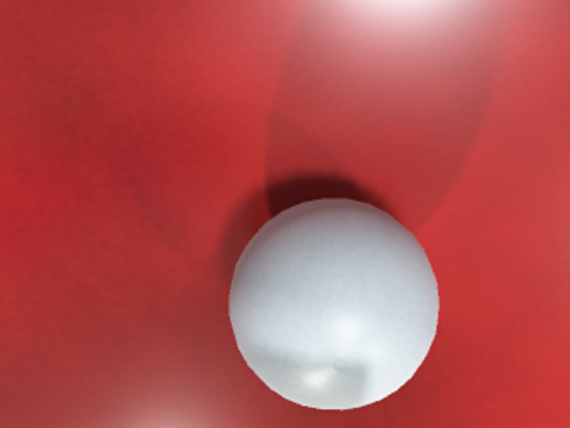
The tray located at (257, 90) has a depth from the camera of 14.1 centimetres.
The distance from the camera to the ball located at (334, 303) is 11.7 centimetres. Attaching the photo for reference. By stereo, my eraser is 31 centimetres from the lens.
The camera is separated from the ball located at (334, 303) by 11.7 centimetres.
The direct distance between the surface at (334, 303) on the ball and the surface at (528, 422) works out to 9.3 centimetres.
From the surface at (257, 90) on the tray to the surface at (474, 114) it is 4.7 centimetres.
